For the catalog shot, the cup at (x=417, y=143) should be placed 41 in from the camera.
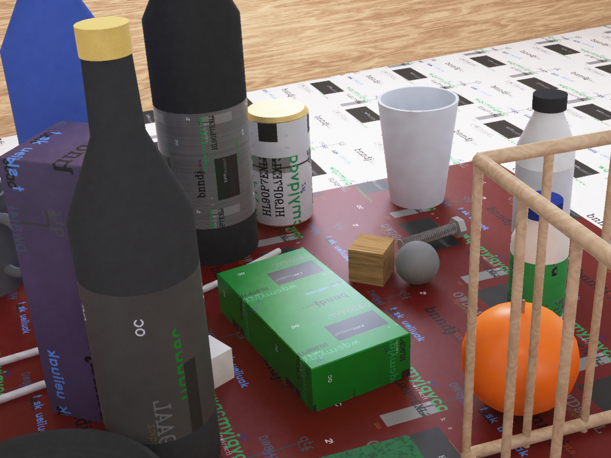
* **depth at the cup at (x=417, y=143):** 36 in
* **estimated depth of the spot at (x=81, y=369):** 25 in
